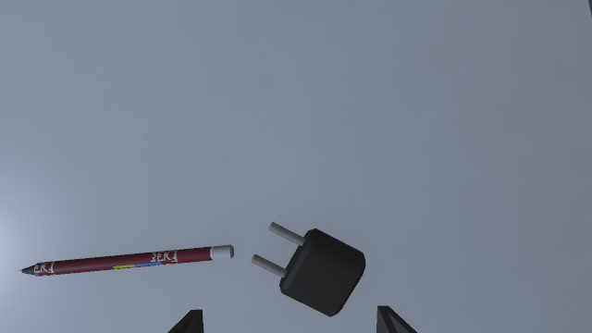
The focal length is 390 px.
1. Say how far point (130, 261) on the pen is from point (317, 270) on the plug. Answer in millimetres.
About 94 mm.
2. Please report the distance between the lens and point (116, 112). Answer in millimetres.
About 188 mm.
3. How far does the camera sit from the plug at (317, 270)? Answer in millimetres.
About 183 mm.
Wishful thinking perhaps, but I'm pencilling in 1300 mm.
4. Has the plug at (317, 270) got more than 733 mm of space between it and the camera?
No.
